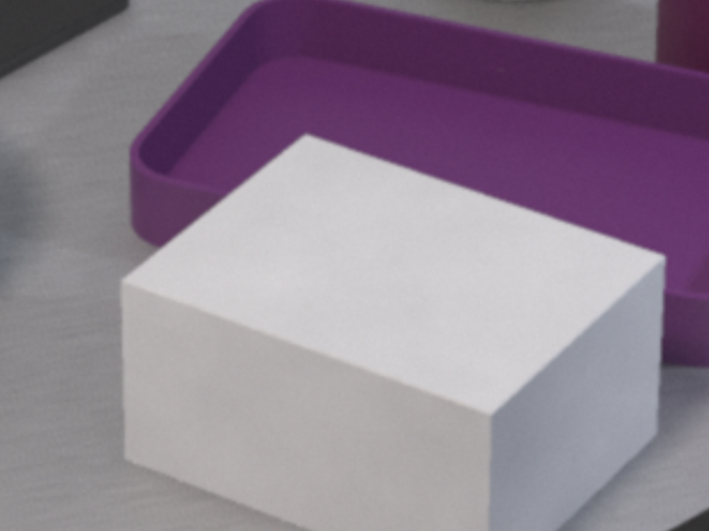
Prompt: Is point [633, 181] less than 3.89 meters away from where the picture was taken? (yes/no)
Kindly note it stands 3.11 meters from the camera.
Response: Yes.

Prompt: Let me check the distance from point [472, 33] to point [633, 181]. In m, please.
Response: 0.16 meters.

